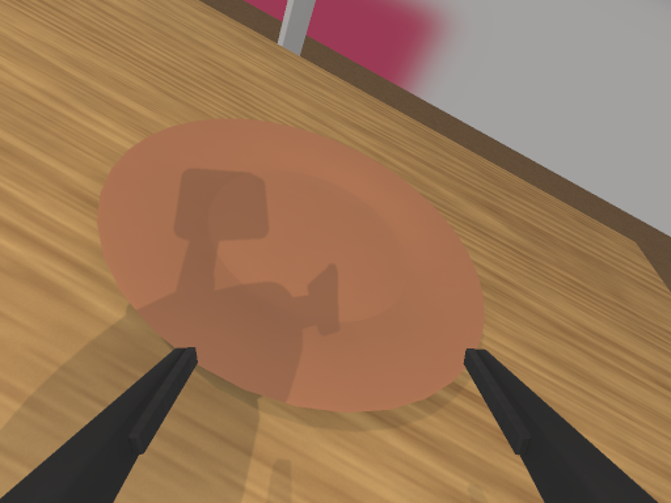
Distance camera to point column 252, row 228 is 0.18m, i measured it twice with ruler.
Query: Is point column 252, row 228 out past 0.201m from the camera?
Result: No.
